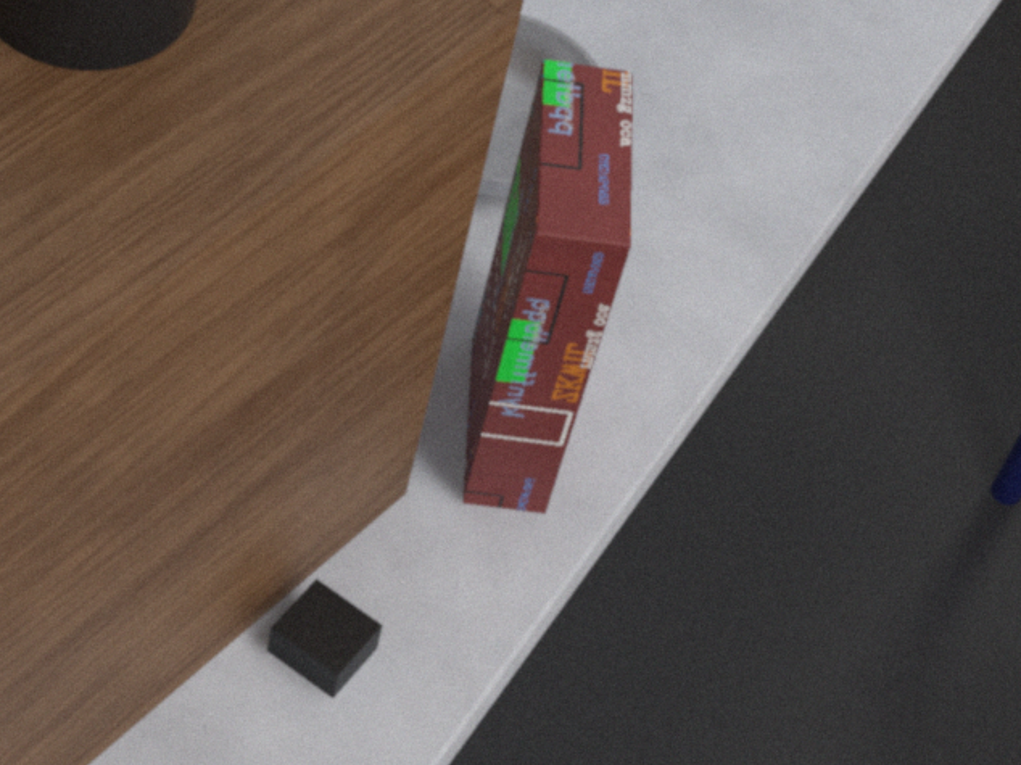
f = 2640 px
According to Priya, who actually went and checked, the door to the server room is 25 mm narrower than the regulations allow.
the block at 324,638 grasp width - 39 mm
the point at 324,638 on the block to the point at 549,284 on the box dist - 184 mm
